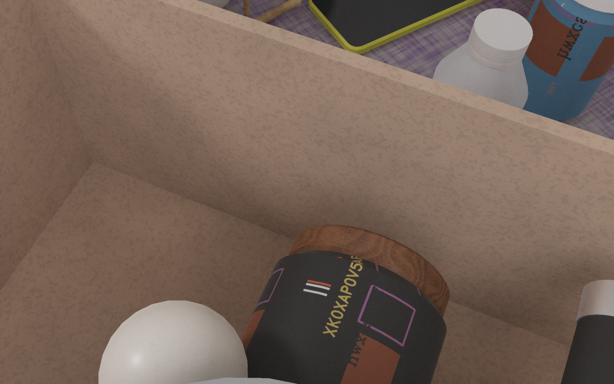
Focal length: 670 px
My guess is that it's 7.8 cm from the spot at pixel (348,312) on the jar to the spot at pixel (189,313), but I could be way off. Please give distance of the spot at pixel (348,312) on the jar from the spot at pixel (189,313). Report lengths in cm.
6.8
